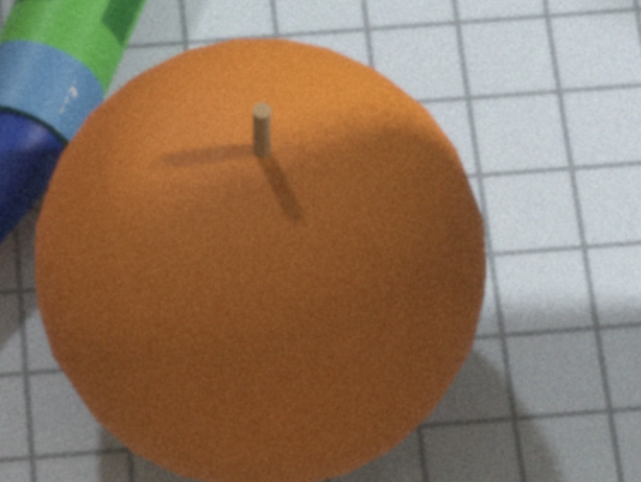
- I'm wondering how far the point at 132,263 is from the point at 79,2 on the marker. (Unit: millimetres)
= 77
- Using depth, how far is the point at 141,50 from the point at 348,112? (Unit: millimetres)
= 83
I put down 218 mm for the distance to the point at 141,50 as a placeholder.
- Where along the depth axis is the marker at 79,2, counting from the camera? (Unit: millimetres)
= 626
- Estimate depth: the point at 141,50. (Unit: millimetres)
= 644
